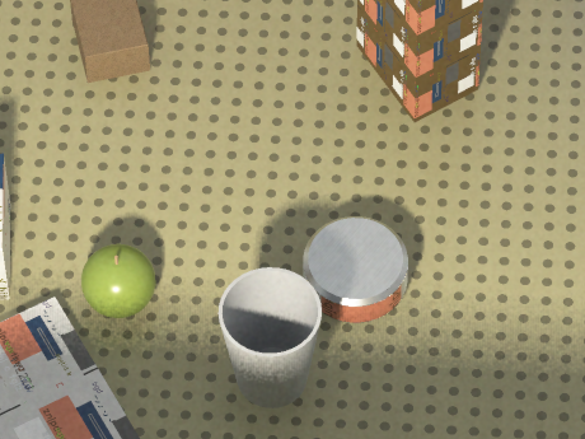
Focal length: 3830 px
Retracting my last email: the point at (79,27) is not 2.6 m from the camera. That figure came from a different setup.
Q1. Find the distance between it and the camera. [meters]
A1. approximately 3.21 m

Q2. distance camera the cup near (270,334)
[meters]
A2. approximately 3.08 m

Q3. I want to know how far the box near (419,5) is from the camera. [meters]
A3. approximately 3.06 m

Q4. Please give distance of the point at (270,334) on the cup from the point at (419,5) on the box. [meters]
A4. approximately 0.29 m

